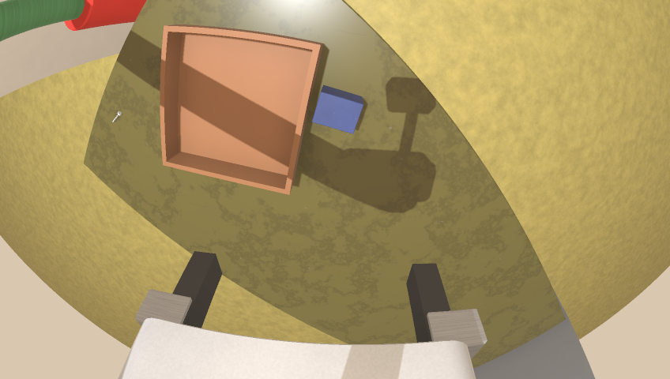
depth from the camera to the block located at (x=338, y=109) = 0.316 m
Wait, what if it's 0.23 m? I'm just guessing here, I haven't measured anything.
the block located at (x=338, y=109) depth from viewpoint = 0.316 m
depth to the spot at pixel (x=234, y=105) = 0.354 m
